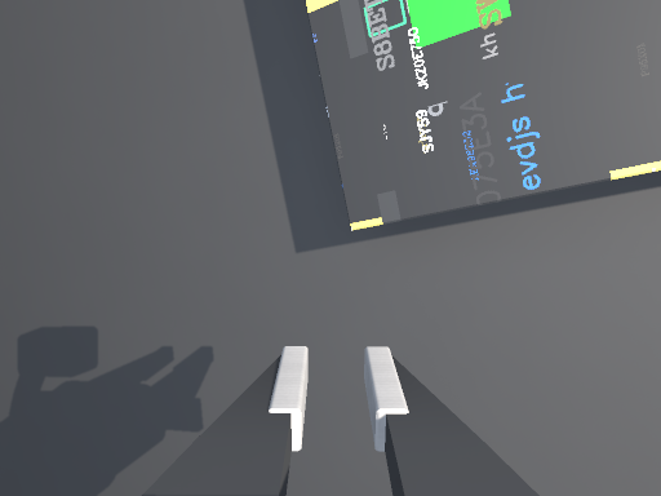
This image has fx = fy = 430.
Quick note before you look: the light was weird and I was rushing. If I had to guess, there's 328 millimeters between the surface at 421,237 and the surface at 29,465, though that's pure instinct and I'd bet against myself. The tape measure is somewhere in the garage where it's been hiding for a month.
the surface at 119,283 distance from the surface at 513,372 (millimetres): 282
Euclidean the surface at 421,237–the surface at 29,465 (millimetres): 429
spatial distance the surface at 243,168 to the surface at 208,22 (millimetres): 95
